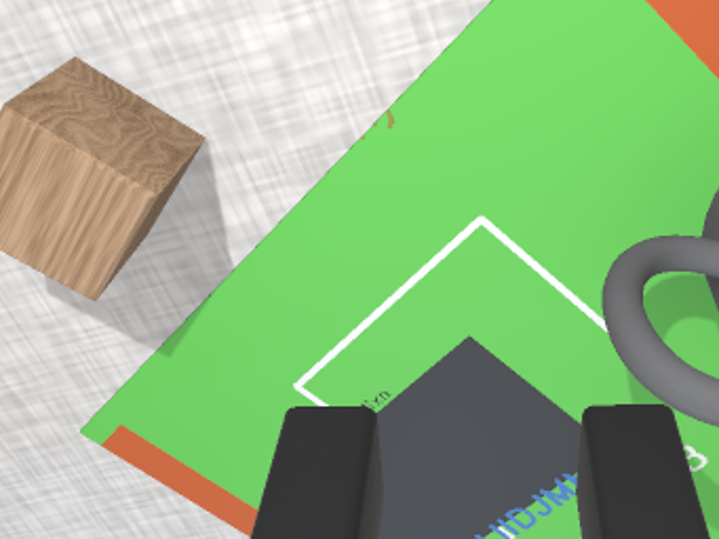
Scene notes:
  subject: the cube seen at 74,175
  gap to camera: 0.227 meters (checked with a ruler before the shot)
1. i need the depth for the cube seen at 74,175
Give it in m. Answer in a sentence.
Seen from the camera, the cube seen at 74,175 lies at a depth of 0.227 meters.
